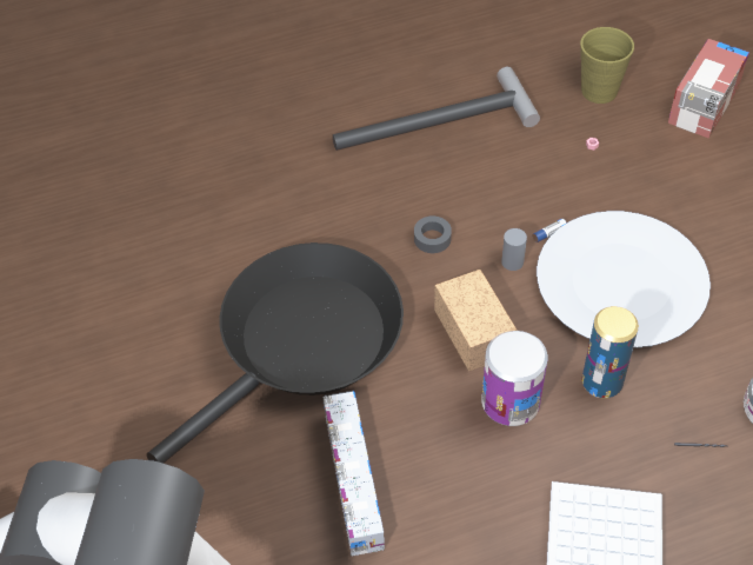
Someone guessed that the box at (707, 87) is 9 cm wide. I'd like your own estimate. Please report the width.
Something like 8 cm.
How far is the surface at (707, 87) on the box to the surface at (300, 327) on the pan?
70 cm or so.
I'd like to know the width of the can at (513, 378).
It measures about 7 cm.
